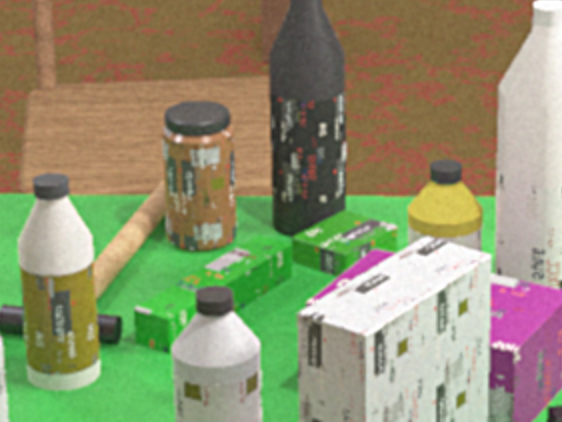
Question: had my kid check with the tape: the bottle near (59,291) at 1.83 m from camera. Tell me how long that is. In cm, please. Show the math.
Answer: Depth = 183.0 cm (your figure)
Opposite edges: (50, 172), (64, 388)
Size in the image = √((64 - 50)² + (388 - 172)²) = 216 px
Focal length ≈ 2020 px
Real size = depth × size in the image / focal length = 183.0 × 216 / 2020 = 19.6 cm
